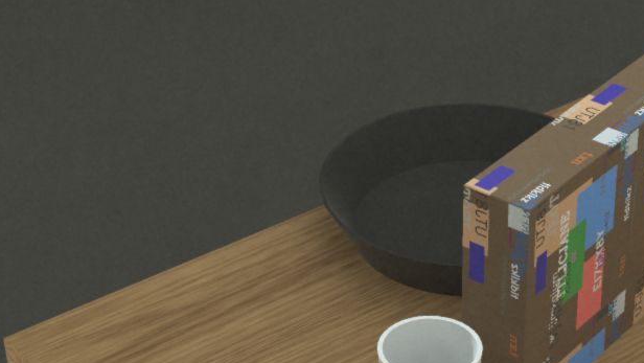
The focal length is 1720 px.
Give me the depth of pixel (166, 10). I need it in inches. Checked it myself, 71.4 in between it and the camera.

71.4 in.

